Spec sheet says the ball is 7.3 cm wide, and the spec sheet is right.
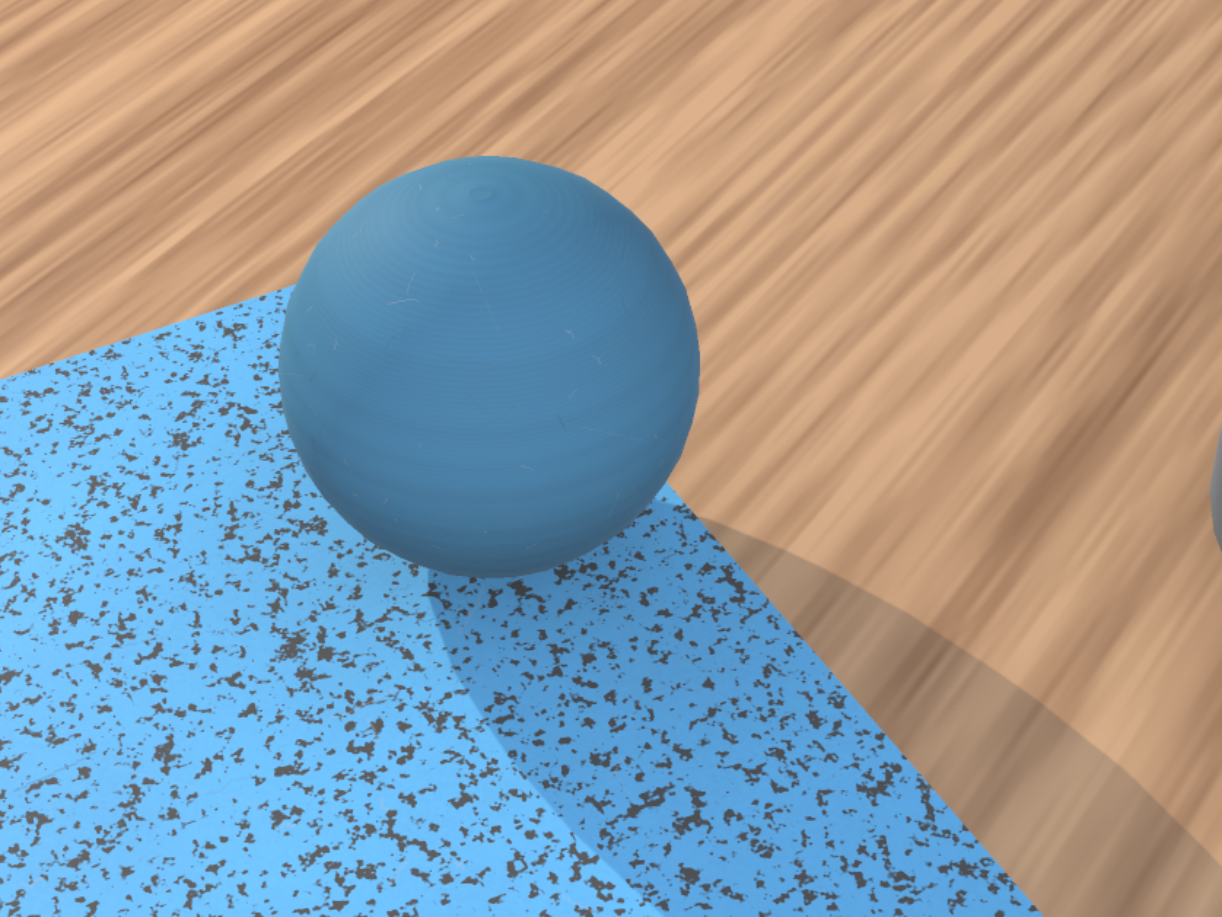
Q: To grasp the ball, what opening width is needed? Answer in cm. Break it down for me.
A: Physical span = 7.3 cm, as given
There's nothing to calculate: the width is 7.3 cm.
